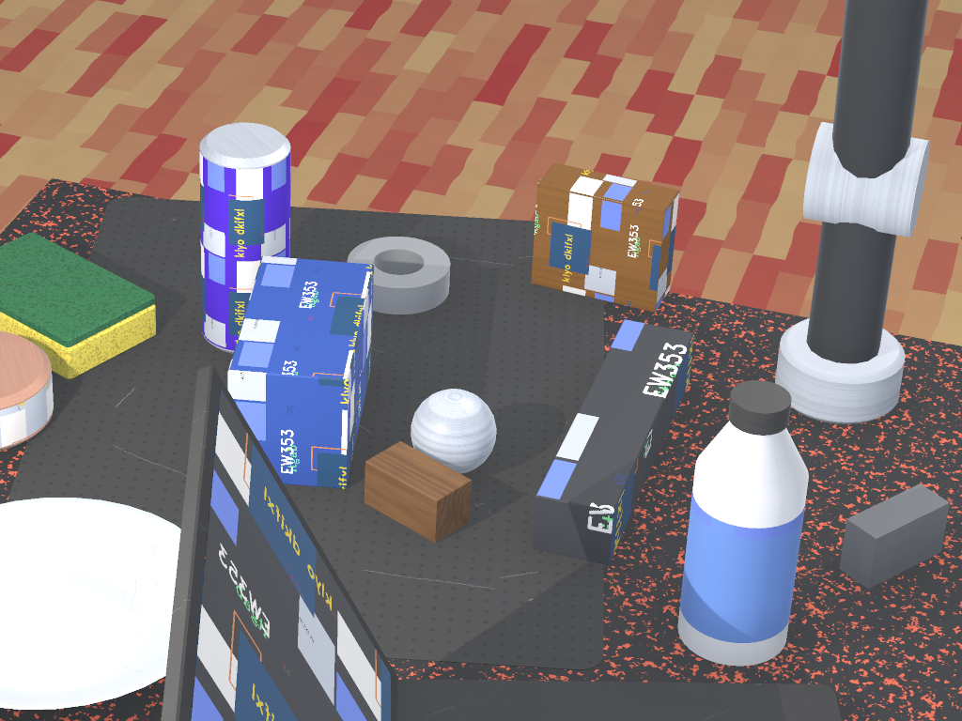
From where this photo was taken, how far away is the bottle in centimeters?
The bottle sits about 129 cm away.
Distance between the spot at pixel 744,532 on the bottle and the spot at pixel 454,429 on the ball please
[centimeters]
21 cm
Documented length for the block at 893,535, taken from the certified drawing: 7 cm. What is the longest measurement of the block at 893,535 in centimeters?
7 cm, going by the figure you gave.
